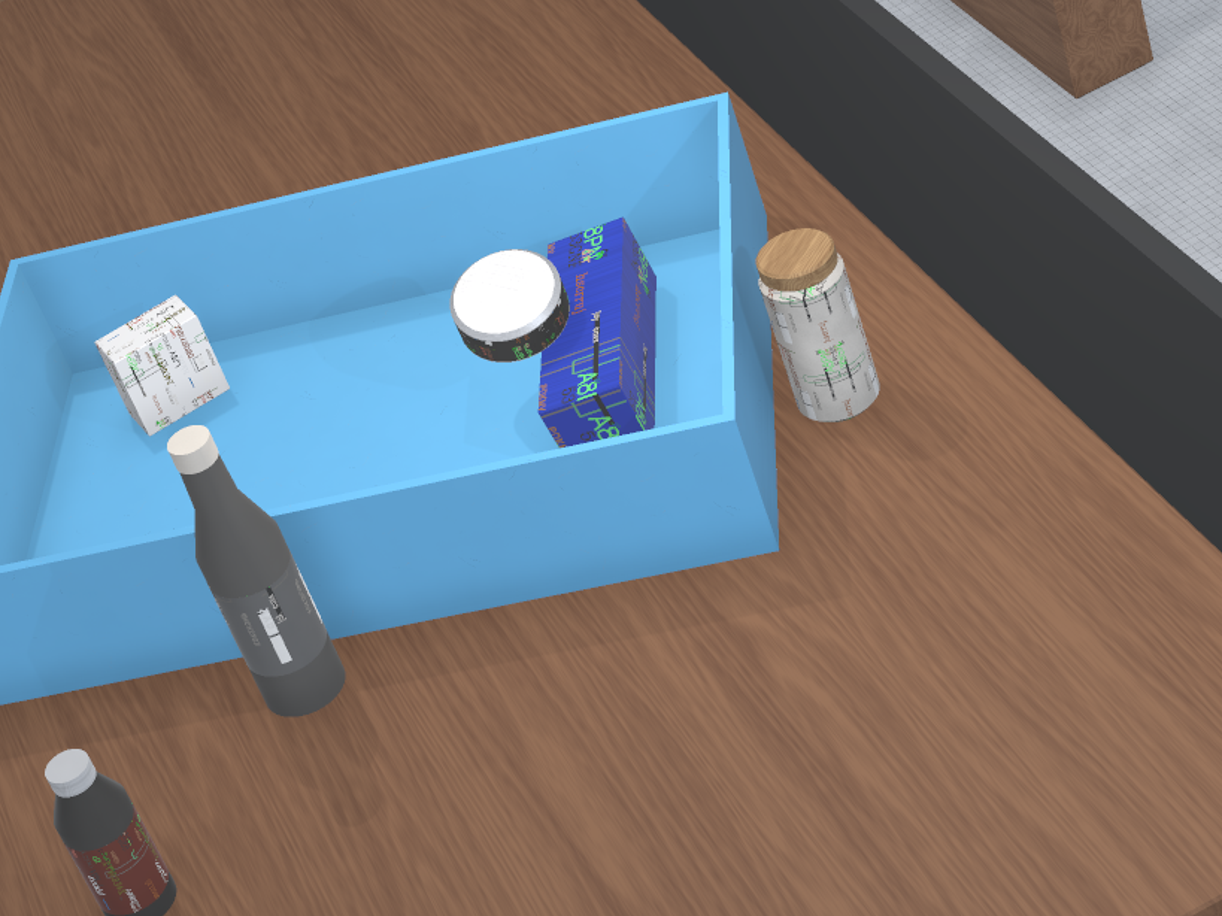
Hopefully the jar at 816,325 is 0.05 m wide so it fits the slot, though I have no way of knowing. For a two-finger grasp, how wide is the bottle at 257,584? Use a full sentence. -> In reality, the bottle at 257,584 is 0.06 m wide.
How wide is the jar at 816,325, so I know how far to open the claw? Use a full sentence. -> For the jar at 816,325, the width is 0.06 m.
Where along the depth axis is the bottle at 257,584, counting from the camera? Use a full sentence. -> Relative to the camera, the bottle at 257,584 sits at a depth of 2.06 m.
